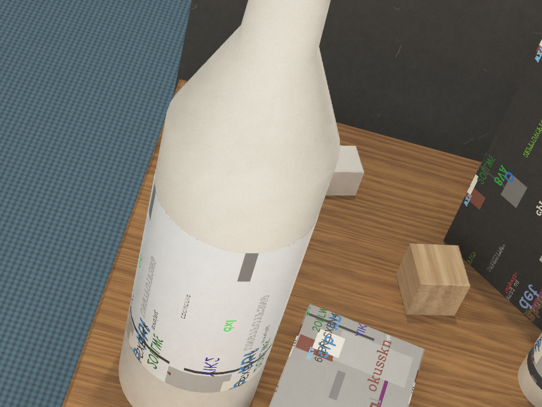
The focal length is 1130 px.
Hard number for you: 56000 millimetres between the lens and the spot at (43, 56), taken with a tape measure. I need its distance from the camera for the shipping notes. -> I think there's been a mix-up: it looks like 1802 millimetres, not 56000 millimetres.
